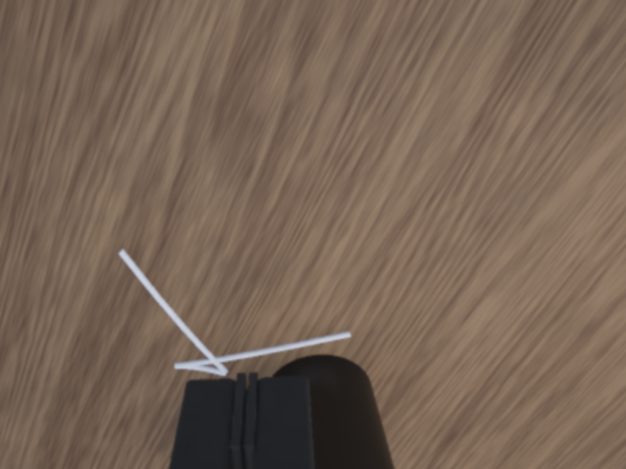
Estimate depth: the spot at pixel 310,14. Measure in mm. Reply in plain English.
Around 309 mm.
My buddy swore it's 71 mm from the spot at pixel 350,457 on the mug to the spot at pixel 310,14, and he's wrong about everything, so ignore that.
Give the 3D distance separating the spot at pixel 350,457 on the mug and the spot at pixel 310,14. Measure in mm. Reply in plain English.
Looks like 270 mm.
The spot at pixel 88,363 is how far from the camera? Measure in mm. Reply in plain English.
Looks like 410 mm.
